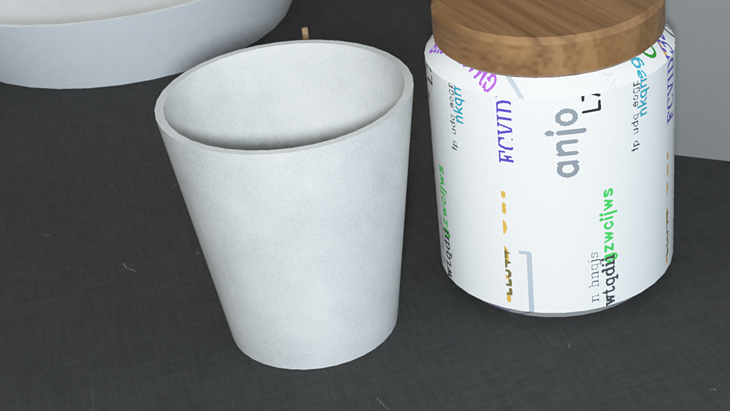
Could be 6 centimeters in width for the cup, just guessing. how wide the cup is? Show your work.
Depth ≈ 50.9 cm
Endpoints: (198, 239), (408, 164)
Span in the image = √((408 - 198)² + (239 - 164)²) = 223 px
Focal length ≈ 1460 px
Real span = depth · span in the image / focal length = 50.9 · 223 / 1460 = 7.8 cm
